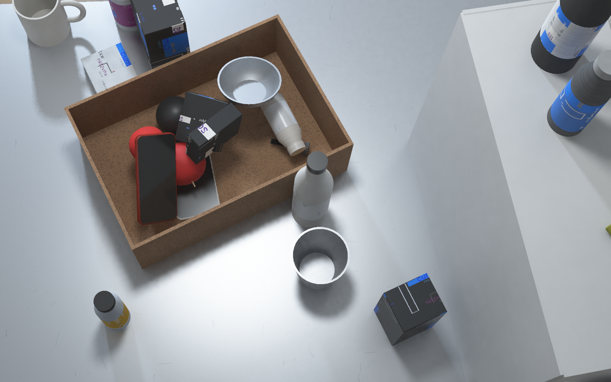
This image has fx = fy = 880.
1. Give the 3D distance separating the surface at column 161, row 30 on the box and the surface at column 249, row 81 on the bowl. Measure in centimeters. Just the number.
16.8
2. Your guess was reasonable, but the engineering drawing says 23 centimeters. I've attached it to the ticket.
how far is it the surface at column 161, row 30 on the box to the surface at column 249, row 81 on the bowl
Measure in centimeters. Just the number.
23
